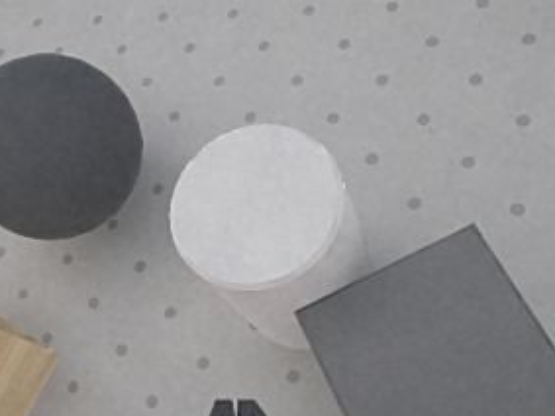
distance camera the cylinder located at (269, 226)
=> About 15.5 cm
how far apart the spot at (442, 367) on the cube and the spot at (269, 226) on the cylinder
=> About 4.5 cm
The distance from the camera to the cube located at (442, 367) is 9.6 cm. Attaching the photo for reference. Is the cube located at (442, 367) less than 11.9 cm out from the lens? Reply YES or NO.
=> YES
